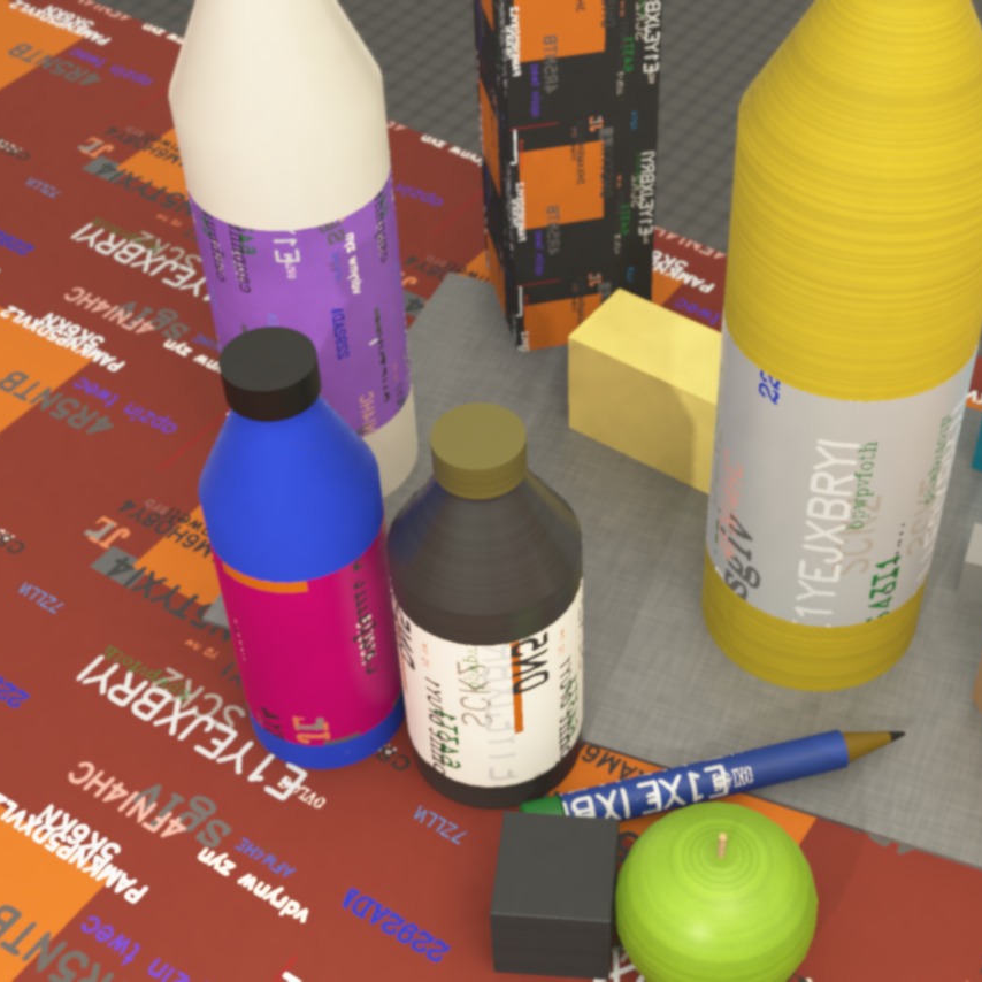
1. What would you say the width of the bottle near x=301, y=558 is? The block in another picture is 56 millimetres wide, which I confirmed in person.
~57 millimetres.
